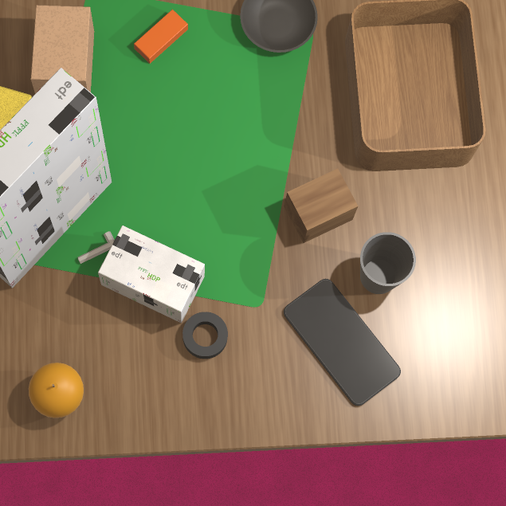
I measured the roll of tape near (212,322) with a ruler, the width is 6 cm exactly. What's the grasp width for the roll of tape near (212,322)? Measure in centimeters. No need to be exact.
6 cm

